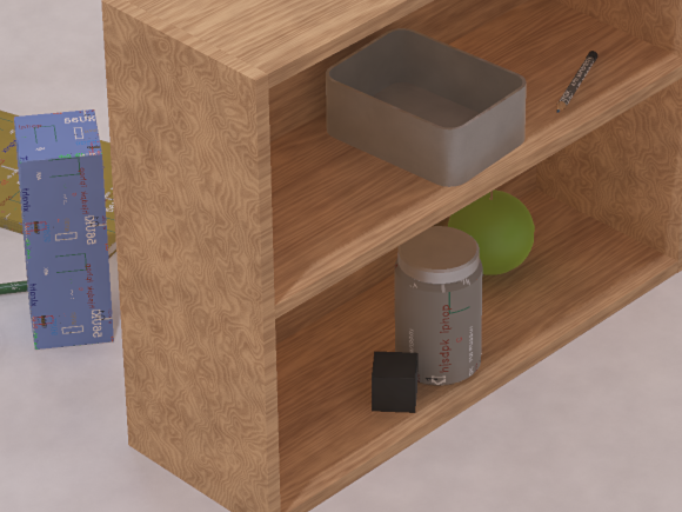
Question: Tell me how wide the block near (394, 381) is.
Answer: About 0.04 m.

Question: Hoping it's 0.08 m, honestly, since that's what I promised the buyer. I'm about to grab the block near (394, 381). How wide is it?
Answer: About 0.04 m.

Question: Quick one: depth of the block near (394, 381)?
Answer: About 2.65 m.

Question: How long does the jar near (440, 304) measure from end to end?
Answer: About 0.14 m.

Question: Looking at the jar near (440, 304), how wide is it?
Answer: About 0.07 m.

